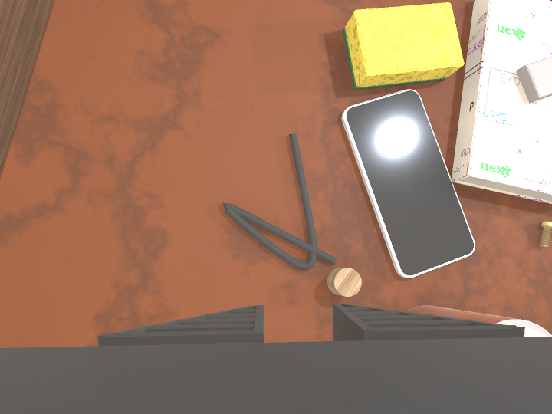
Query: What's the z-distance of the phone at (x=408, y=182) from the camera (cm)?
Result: Somewhere near 40.3 cm.
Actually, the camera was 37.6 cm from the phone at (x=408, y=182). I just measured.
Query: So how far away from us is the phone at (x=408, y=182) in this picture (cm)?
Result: I'll go with the given 37.6 cm.
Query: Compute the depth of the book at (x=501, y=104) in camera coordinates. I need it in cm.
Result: The camera is 37.7 cm from the book at (x=501, y=104).
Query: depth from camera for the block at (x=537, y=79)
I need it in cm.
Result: 37 cm.
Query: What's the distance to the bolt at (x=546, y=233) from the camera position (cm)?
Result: 39.1 cm.
